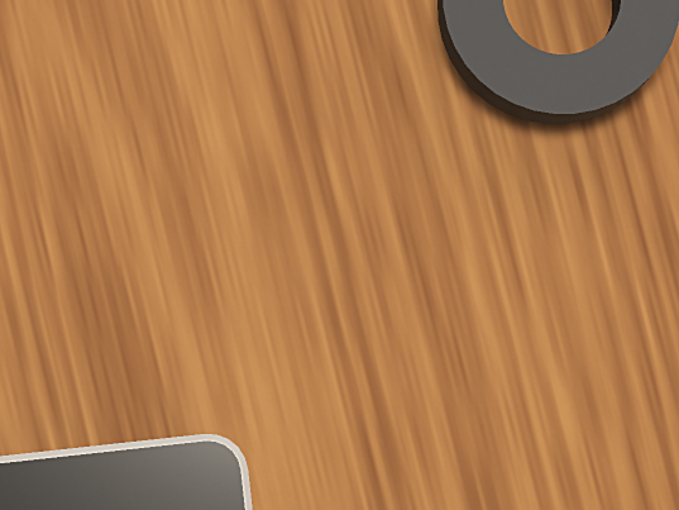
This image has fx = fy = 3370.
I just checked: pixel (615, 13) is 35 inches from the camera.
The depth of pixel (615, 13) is 35 inches.
